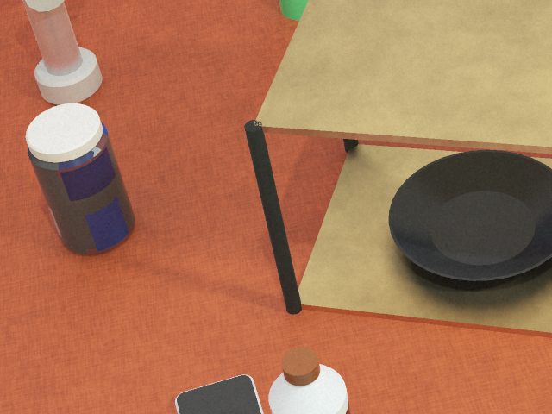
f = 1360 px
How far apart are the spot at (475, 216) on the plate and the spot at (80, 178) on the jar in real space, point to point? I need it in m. approx. 0.39 metres
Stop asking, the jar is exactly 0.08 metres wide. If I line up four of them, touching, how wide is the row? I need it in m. 0.32 metres
